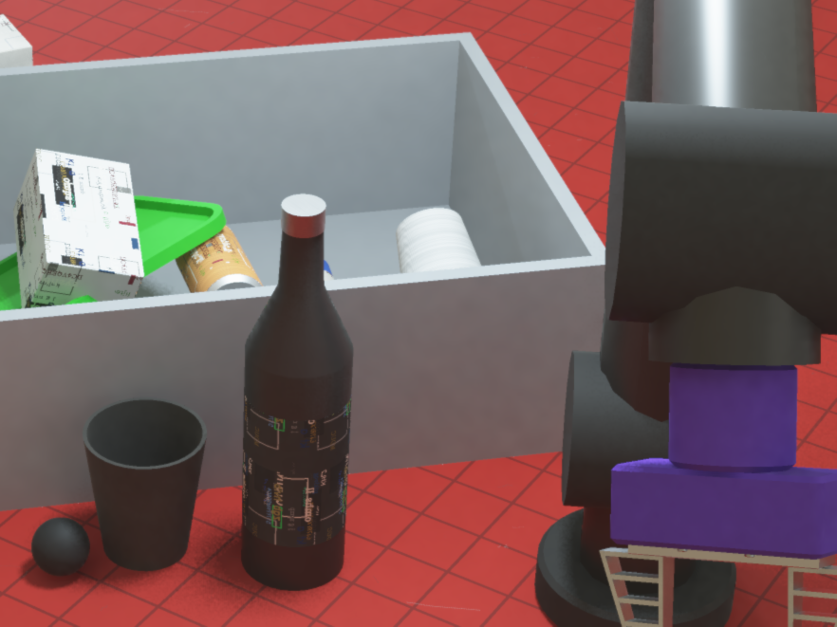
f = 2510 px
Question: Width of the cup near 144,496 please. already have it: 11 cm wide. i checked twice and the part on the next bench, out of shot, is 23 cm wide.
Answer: 11 cm

